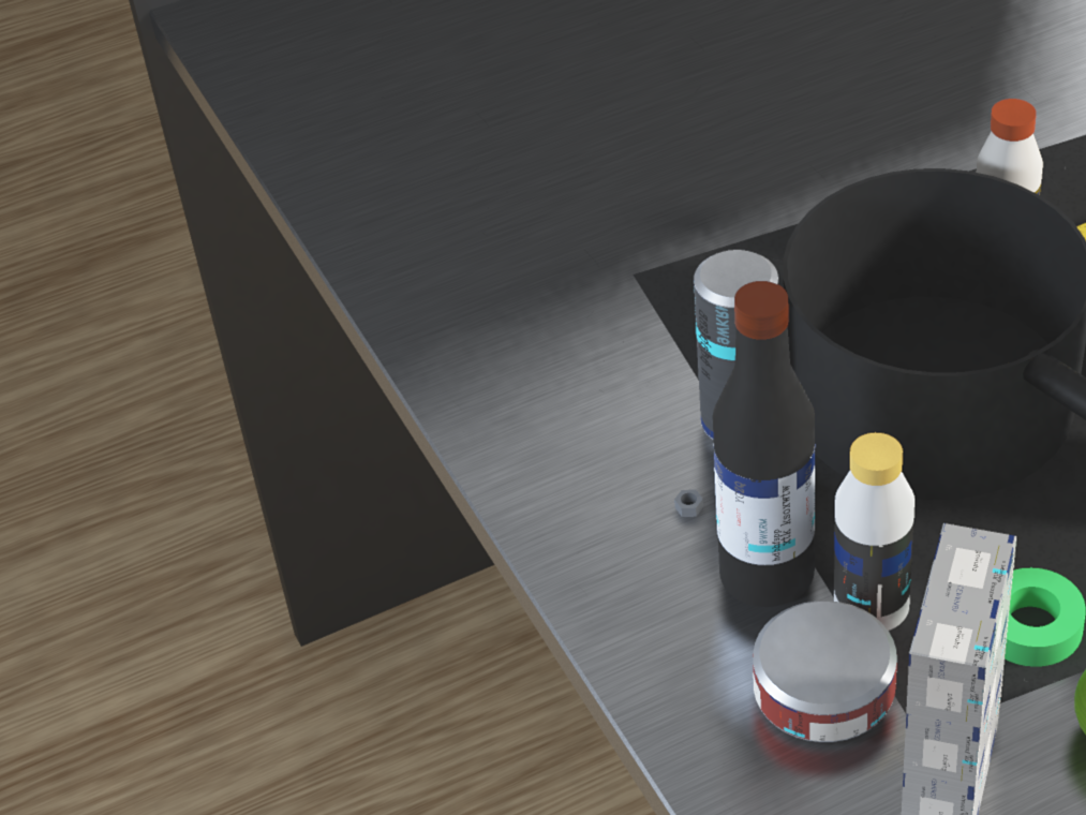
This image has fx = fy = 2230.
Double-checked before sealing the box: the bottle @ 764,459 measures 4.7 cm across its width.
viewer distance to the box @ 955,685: 92.8 cm
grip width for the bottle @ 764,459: 4.7 cm
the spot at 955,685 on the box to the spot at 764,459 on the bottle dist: 16.6 cm
